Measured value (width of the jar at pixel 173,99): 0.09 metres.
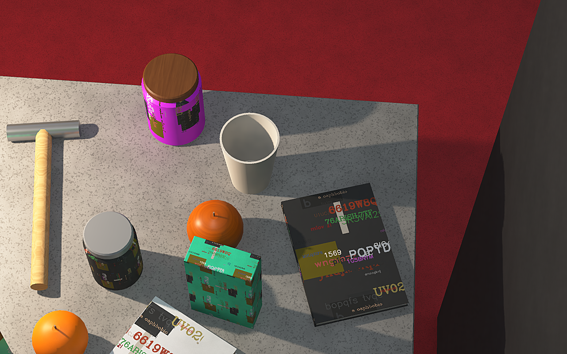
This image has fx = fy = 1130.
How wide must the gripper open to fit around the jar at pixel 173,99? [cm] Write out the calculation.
Actual span = 9.0 cm (from the question)
There's nothing to calculate: the width is 9.0 cm.
